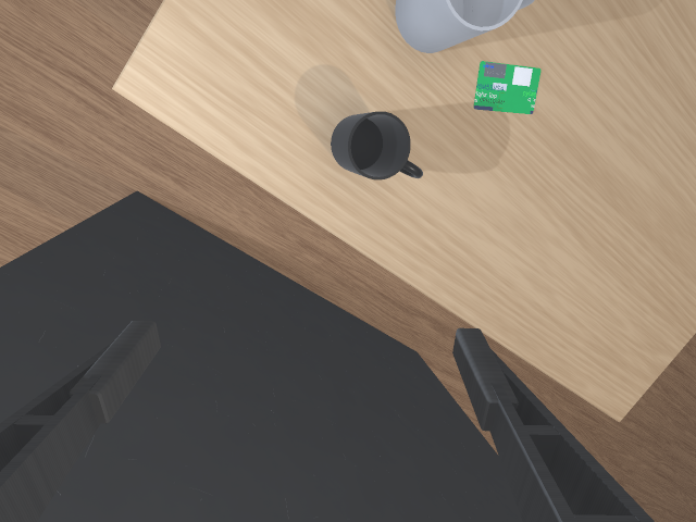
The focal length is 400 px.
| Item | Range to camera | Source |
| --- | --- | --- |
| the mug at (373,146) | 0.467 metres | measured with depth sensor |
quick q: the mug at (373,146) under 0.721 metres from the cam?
Yes.
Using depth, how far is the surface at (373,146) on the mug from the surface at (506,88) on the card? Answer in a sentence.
In the real scene, the surface at (373,146) on the mug and the surface at (506,88) on the card are separated by 0.184 metres, point to point.
